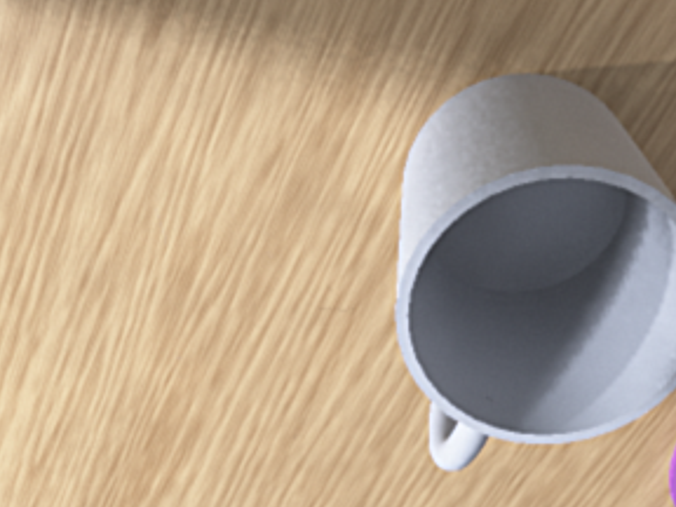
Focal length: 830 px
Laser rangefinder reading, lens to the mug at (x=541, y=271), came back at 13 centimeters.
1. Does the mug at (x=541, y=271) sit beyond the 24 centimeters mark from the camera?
no
